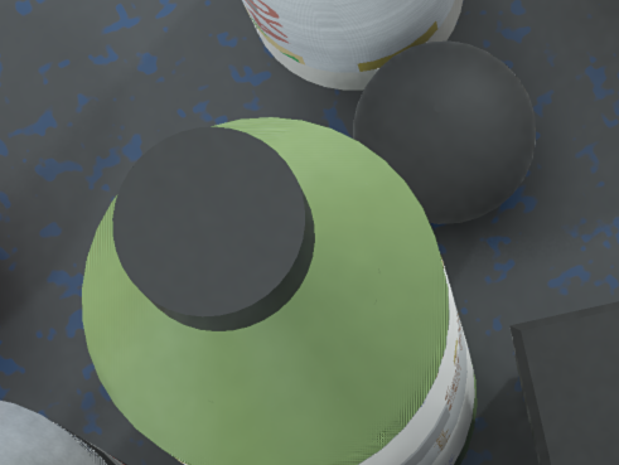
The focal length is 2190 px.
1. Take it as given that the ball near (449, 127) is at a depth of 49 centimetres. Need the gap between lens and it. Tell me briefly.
The camera is 49 centimetres from the ball near (449, 127).
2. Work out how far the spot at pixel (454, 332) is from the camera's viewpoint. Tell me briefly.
The camera is 42 centimetres from the spot at pixel (454, 332).
